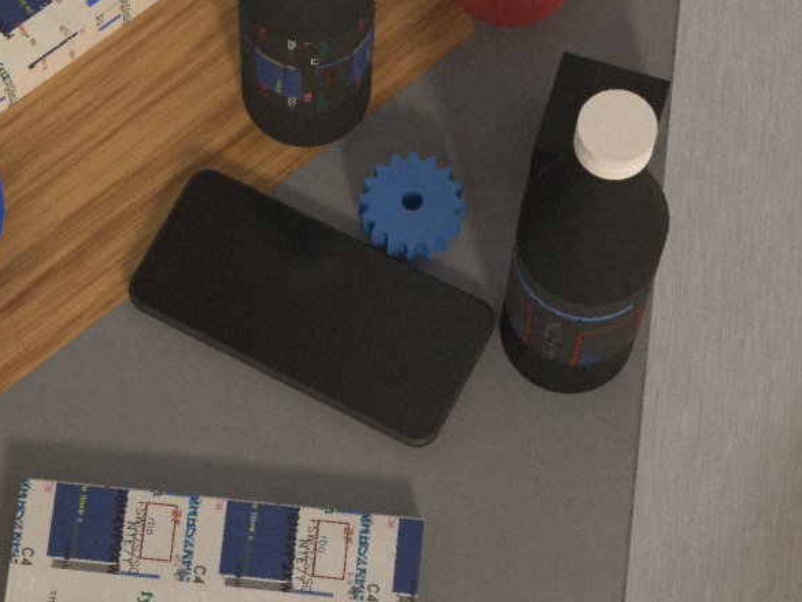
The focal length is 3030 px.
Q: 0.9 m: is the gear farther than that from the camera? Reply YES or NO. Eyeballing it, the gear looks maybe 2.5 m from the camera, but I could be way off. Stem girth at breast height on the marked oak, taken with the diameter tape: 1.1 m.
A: YES.
